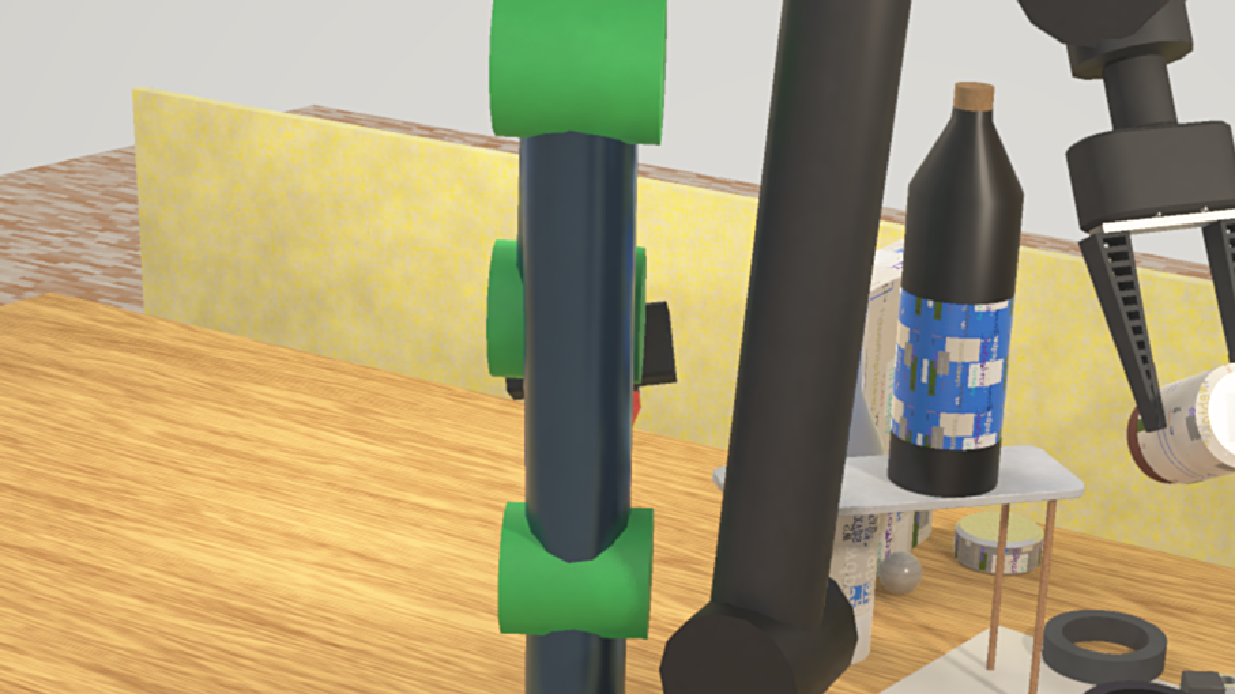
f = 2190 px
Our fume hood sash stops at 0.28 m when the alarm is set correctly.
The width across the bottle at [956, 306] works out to 0.09 m.
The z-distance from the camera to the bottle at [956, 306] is 1.64 m.
